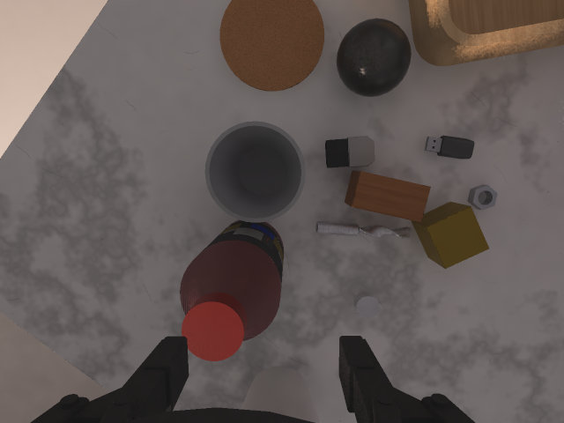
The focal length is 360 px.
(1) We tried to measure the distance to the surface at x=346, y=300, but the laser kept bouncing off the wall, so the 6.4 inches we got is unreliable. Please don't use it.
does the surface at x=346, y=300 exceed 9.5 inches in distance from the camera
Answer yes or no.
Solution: Yes
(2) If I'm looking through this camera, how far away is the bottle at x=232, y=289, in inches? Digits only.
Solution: 7.6
